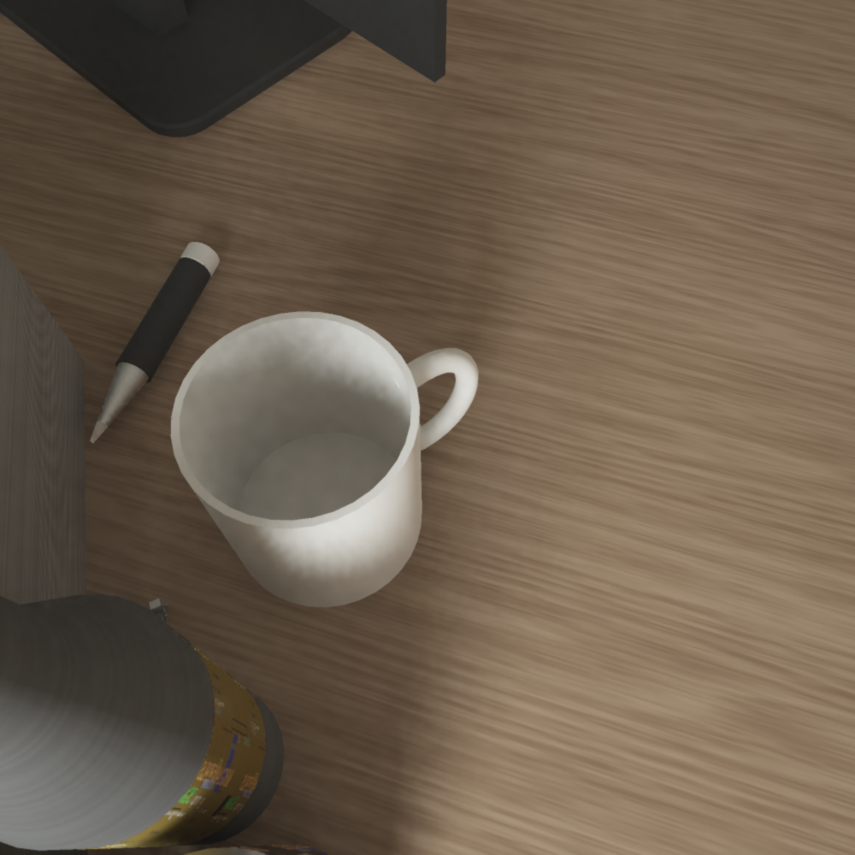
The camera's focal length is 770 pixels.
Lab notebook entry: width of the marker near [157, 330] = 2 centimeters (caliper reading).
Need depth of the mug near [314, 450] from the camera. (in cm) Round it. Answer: 41 centimeters
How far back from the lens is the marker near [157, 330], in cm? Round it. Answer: 43 centimeters
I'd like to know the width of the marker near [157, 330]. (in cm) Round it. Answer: 2 centimeters
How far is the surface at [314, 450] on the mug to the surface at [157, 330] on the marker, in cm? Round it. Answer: 11 centimeters
